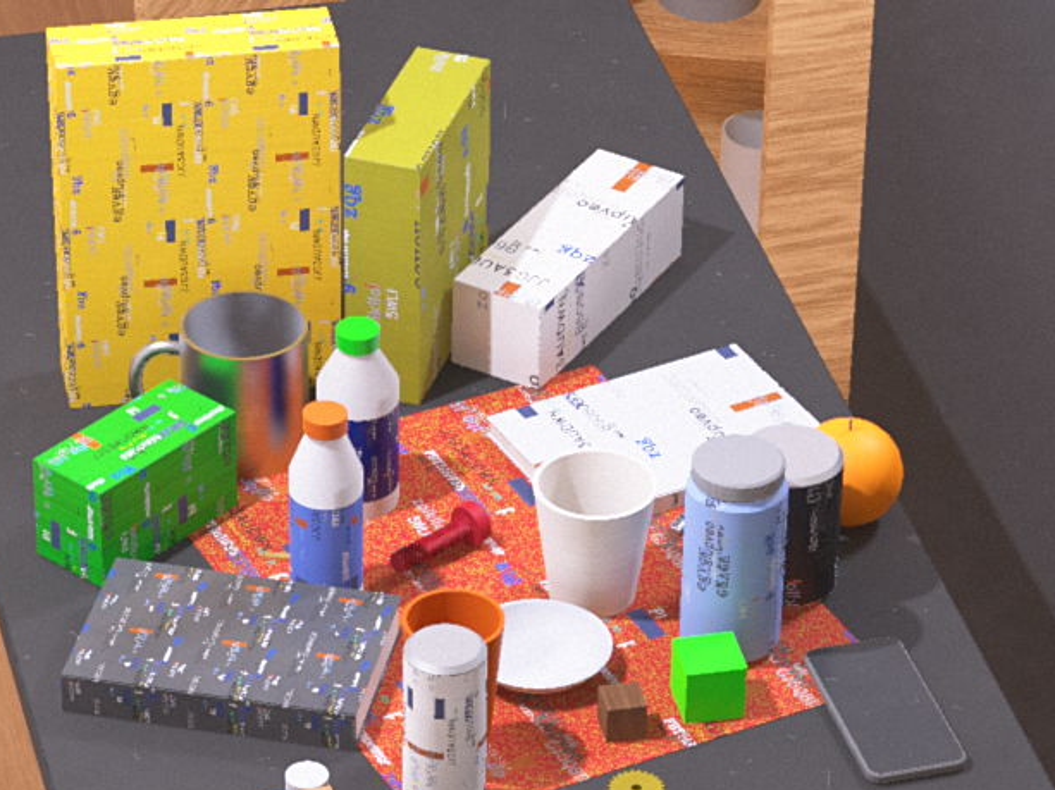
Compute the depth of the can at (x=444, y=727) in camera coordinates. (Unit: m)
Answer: 3.17 m
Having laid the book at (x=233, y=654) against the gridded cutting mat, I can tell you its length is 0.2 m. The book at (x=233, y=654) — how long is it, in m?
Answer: 0.2 m
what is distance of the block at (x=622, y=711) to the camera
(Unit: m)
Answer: 3.23 m
